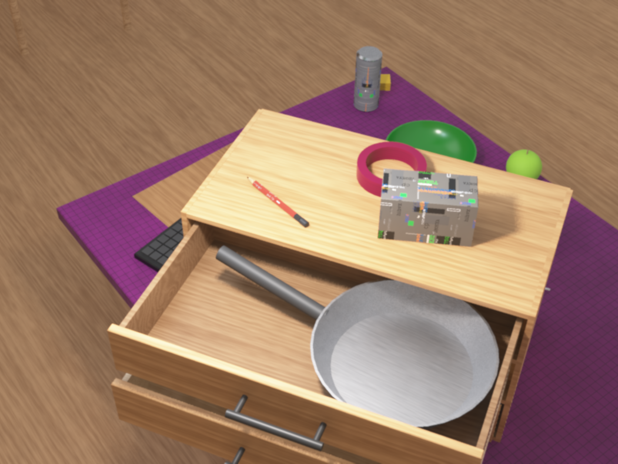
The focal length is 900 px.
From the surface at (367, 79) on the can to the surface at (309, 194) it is 62.4 centimeters.
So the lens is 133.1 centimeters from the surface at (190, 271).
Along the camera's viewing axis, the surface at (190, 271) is 133.1 centimeters out.
